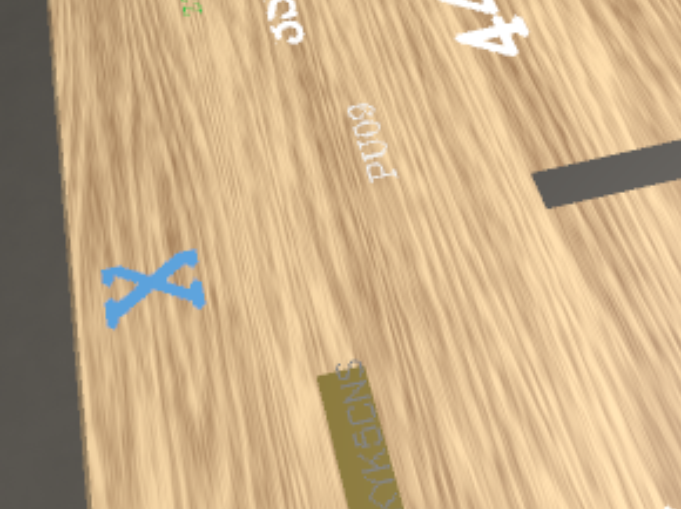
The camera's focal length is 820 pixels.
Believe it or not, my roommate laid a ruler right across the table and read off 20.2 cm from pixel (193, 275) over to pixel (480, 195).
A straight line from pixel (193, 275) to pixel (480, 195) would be 20.2 cm long.
